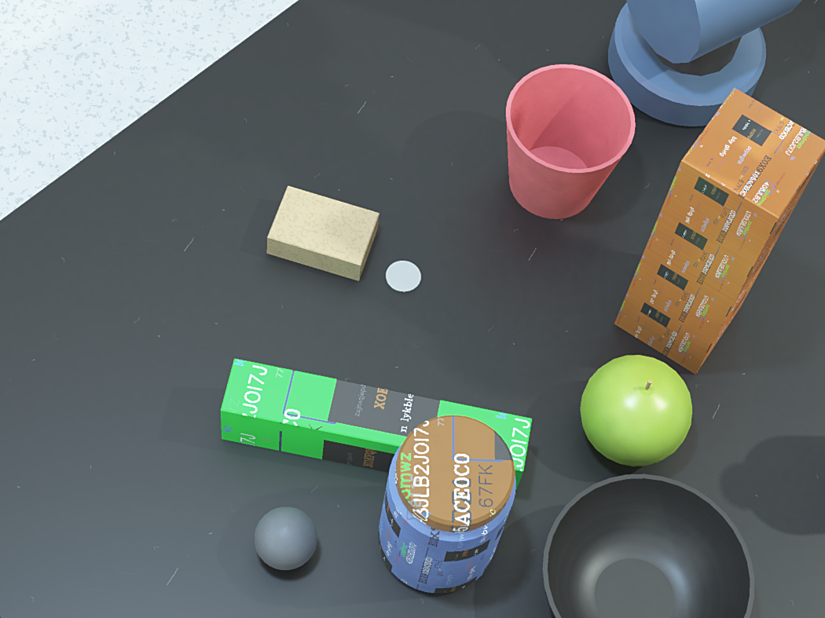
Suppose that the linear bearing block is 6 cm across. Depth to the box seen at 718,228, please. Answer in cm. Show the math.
Physical span ≈ 7.3 cm
Edges: (664, 203), (766, 258)
Span in the image = √((766 - 664)² + (258 - 203)²) = 116 px
Focal length ≈ 1680 px
Distance from the camera = focal length × physical span / span in the image = 1680 × 7.3 / 116 = 105.7 cm
